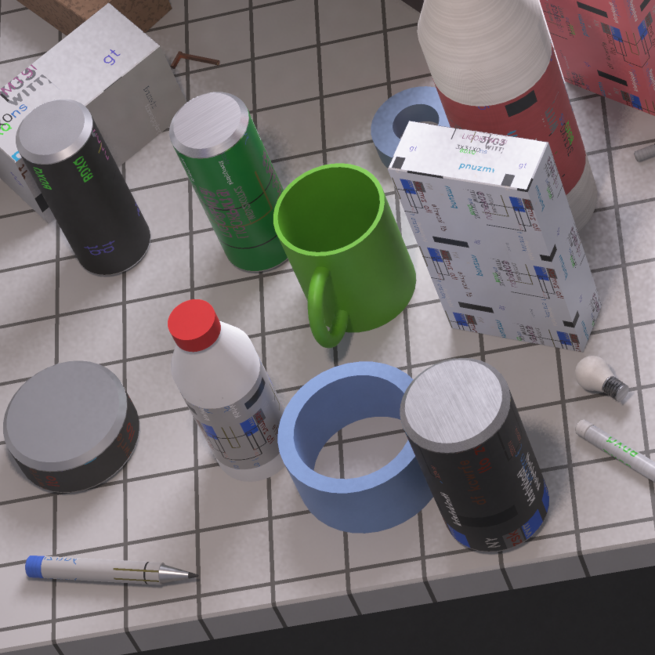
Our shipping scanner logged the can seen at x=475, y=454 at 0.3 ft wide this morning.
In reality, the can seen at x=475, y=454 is 0.3 ft wide.
